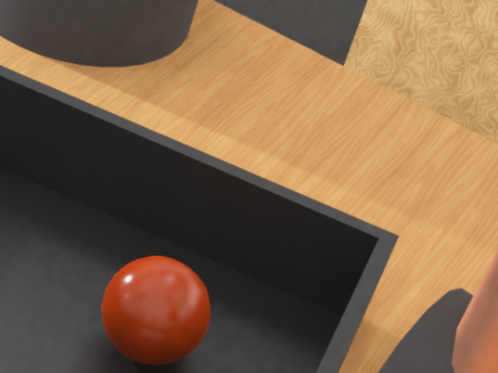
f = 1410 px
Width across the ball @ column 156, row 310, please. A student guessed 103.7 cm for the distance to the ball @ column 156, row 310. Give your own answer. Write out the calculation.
Distance from the camera: about 84.6 cm
Endpoints: (110, 283), (201, 338)
Size in the image = sqrt((201 - 110)^2 + (338 - 283)^2) = 106 px
True size = distance from the camera * size in the image / focal length = 84.6 * 106 / 1410 = 6.4 cm
